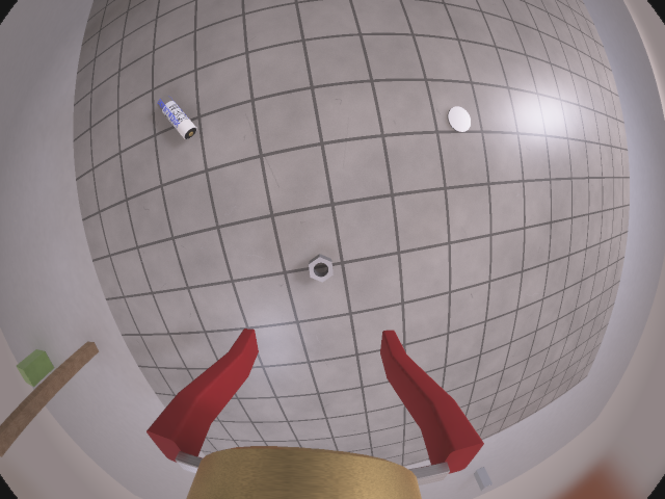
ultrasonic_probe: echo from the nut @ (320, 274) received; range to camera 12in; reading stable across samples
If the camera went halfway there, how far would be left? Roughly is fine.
6in

